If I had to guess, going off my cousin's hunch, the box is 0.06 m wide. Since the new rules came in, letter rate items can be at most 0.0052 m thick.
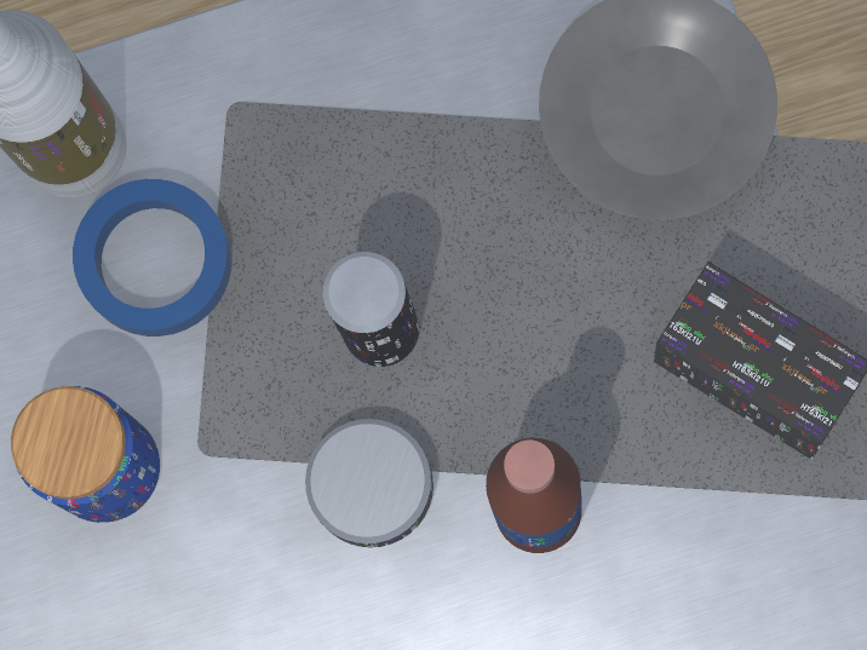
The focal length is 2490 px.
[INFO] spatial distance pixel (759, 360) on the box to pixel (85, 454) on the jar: 0.44 m
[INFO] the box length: 0.13 m
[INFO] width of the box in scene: 0.08 m
